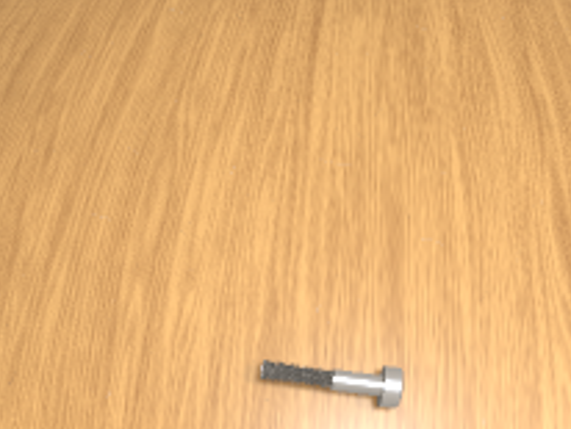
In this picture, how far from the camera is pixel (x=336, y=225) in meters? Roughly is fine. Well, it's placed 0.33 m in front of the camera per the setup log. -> 0.33 m
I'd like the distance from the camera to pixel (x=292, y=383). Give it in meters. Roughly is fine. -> approximately 0.28 m
